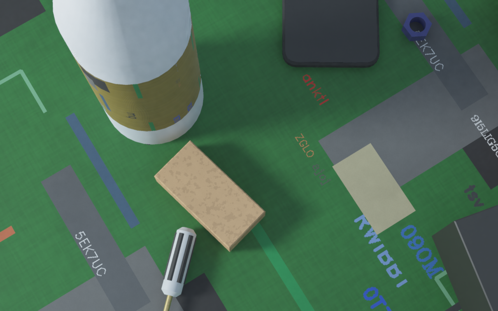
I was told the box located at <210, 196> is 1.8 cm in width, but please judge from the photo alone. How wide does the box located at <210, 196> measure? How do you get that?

Depth ≈ 64.7 cm
Endpoints: (191, 214), (228, 176)
Size in pixels = √((228 - 191)² + (214 - 176)²) = 53 px
Focal length ≈ 890 px
True size = depth · size in pixels / focal length = 64.7 · 53 / 890 = 3.9 cm
